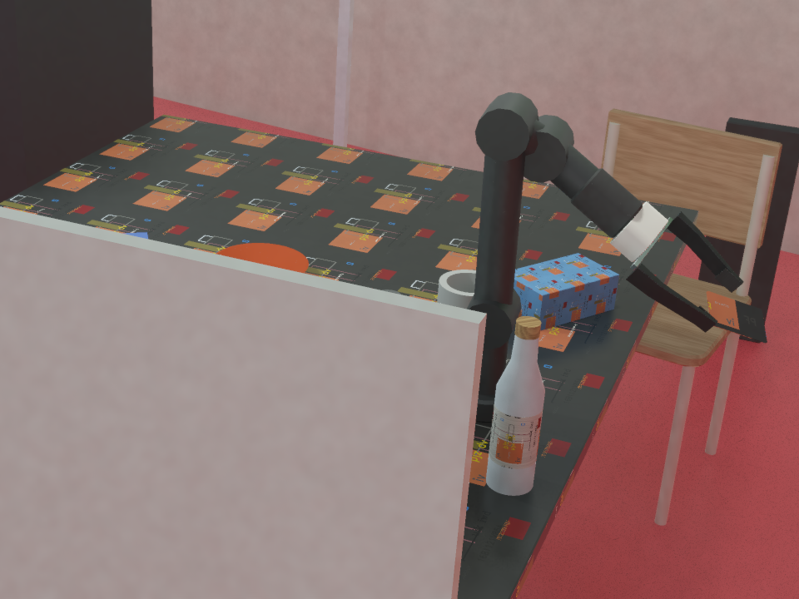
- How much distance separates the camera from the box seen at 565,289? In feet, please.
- Its depth is about 6.7 ft.
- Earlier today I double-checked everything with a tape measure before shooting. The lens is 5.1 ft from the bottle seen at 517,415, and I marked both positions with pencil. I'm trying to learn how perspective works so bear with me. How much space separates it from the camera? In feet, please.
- It's 5.1 ft, as stated.
